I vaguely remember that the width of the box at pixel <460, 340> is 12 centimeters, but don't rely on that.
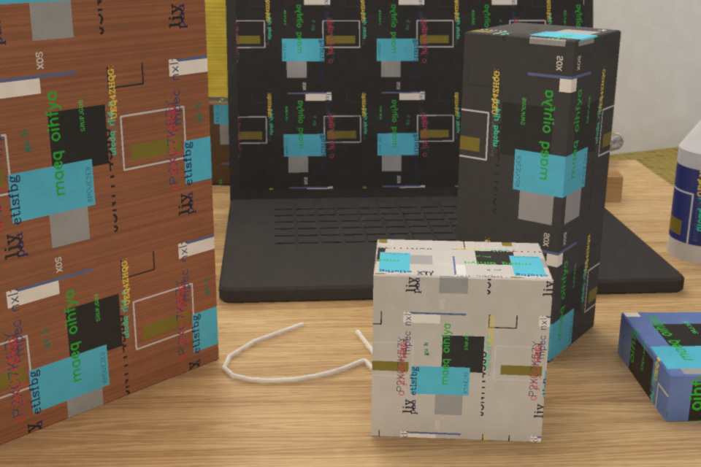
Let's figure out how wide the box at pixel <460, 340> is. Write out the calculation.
Depth ≈ 49.4 cm
Edges: (372, 338), (547, 343)
Size in the image = √((547 − 372)² + (343 − 338)²) = 175 px
Focal length ≈ 960 px
Real size = depth × size in the image ÷ focal length = 49.4 × 175 ÷ 960 = 9.0 cm
